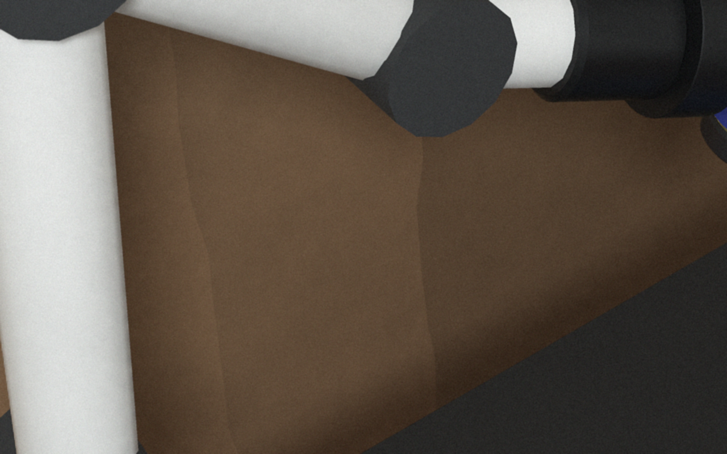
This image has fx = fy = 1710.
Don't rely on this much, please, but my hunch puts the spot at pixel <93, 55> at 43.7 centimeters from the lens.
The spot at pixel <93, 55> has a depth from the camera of 60.2 centimeters.
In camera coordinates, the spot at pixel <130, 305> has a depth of 116.8 centimeters.
